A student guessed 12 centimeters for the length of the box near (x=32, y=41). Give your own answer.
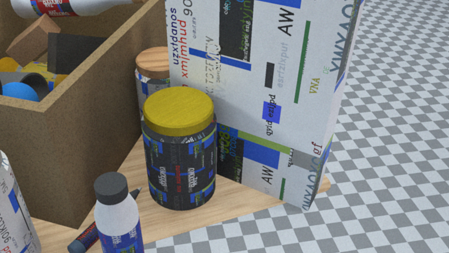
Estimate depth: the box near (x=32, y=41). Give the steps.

Physical span ≈ 8.6 cm
Edge pixels: (13, 58), (55, 23)
Apparent span = √((55 − 13)² + (58 − 23)²) = 55 px
Focal length ≈ 420 px
Depth = focal length × physical span / apparent span = 420 × 8.6 / 55 = 65.7 cm
